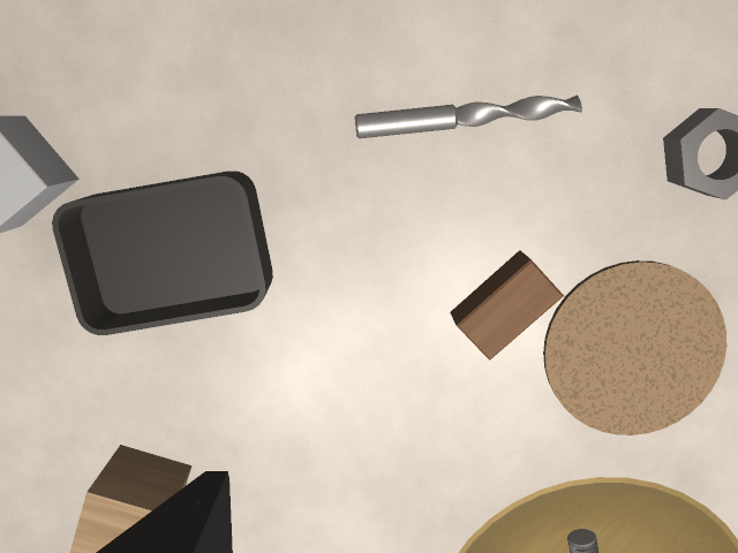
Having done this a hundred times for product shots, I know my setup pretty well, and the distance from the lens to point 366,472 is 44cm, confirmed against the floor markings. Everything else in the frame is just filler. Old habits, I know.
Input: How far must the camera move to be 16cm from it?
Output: 28cm
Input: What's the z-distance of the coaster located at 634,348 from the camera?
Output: Around 42cm
